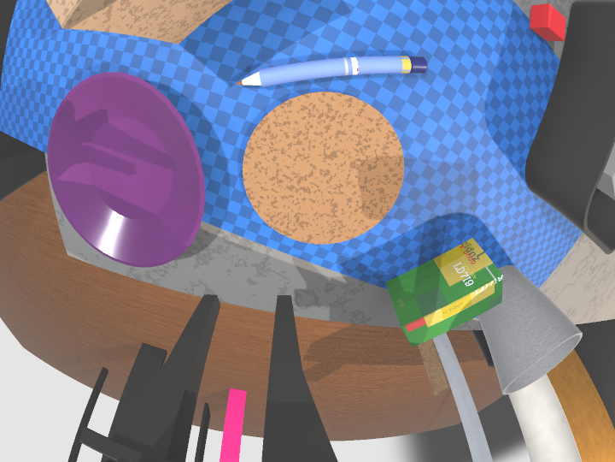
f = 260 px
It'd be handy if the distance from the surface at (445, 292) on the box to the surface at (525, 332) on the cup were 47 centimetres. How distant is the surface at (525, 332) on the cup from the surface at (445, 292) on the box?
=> 9 centimetres.
